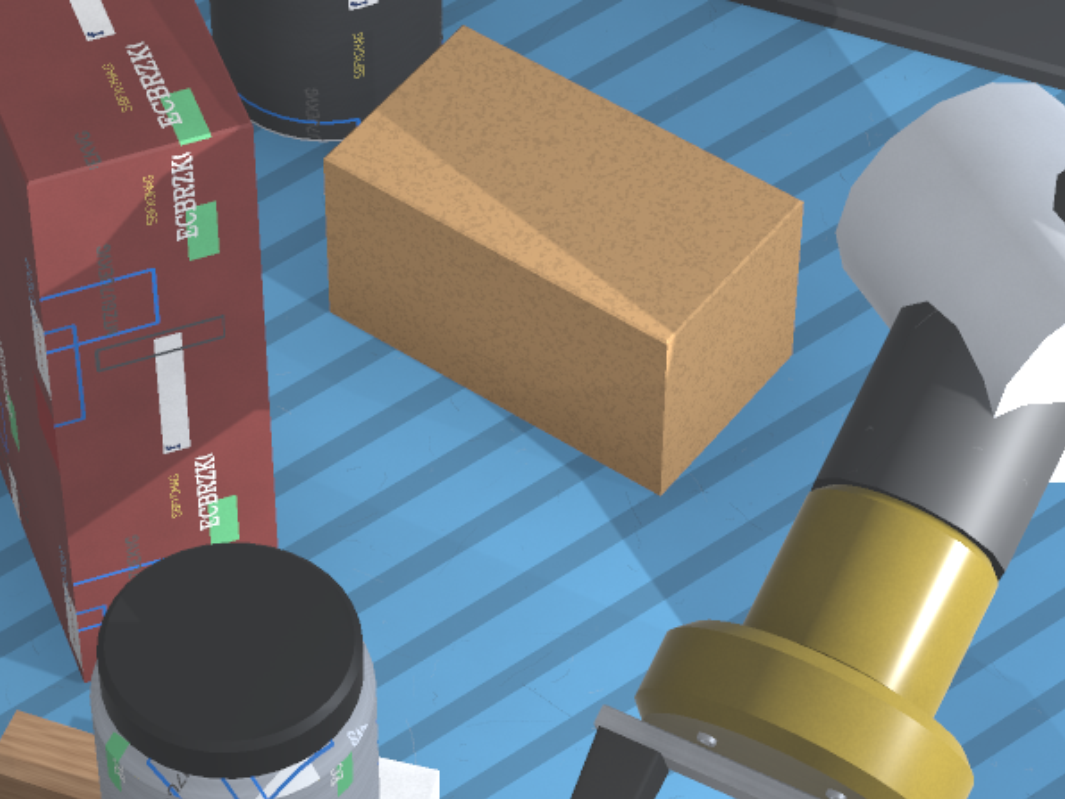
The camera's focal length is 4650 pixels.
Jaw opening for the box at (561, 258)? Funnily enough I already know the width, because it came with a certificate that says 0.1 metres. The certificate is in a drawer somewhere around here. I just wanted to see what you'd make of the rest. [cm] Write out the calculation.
Actual size = 10.0 cm (your figure)
Answer: 10.0 cm
